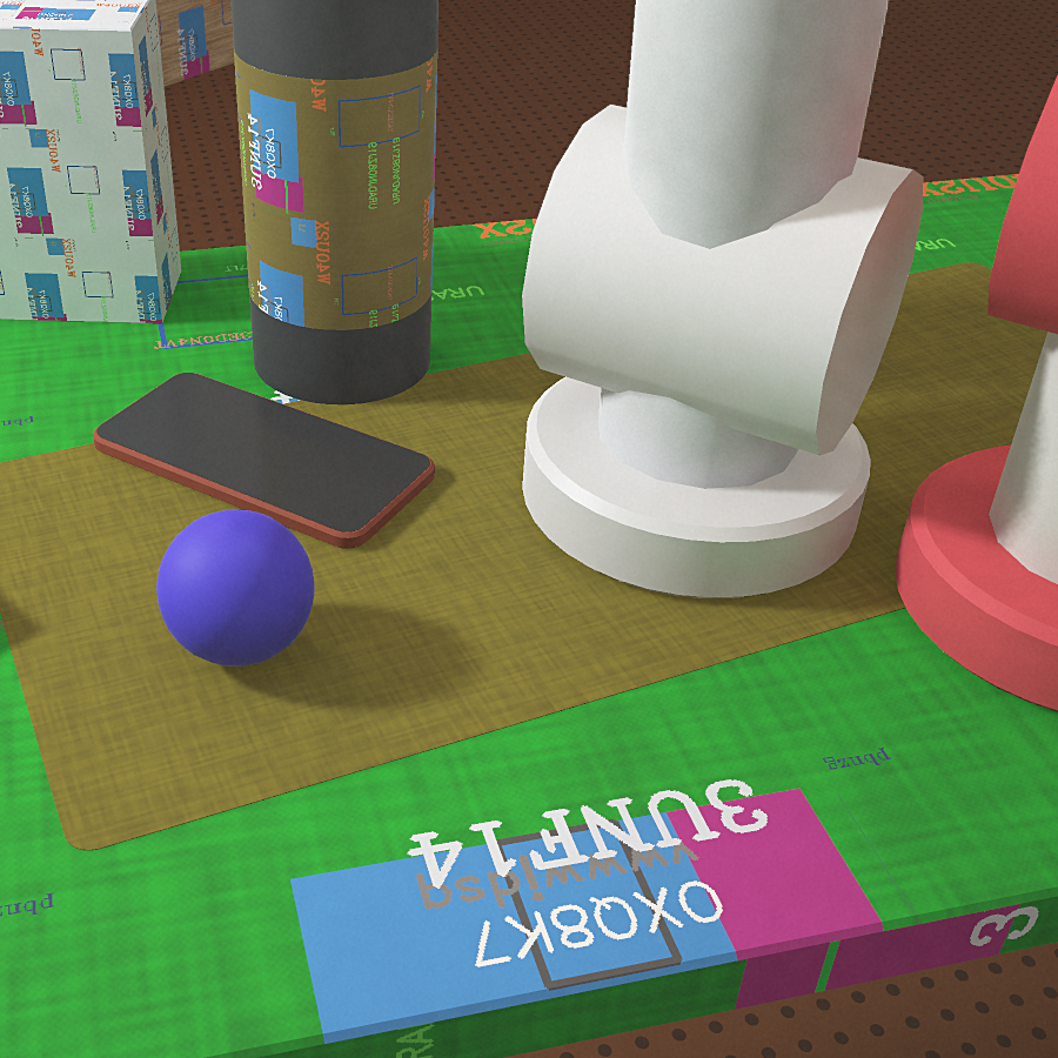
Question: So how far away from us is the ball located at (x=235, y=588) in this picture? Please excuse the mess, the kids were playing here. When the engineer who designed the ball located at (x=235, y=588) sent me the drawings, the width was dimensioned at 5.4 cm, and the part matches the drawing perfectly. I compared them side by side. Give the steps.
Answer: Physical size ≈ 5.4 cm (your figure)
Edge pixels: (158, 588), (313, 588)
Size in the image = 313 - 158 = 155 px
Focal length ≈ 1400 px
Depth = focal length * physical size / size in the image = 1400 * 5.4 / 155 = 48.8 cm
